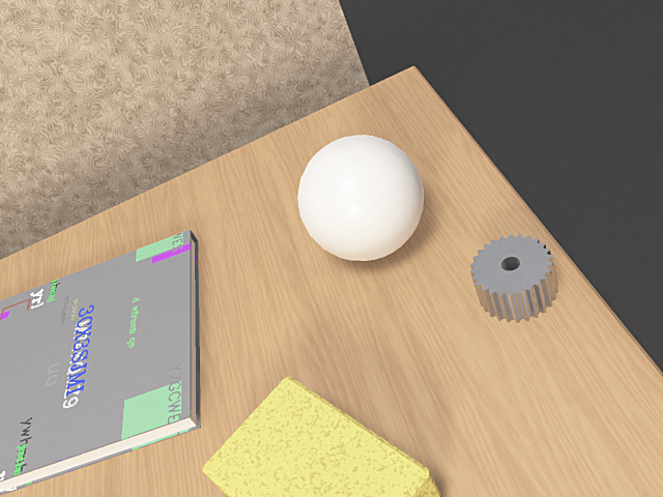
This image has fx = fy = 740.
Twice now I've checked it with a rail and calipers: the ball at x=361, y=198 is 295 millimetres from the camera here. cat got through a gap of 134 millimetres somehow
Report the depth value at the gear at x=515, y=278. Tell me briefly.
Seen from the camera, the gear at x=515, y=278 lies at a depth of 277 millimetres.
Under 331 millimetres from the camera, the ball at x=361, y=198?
yes
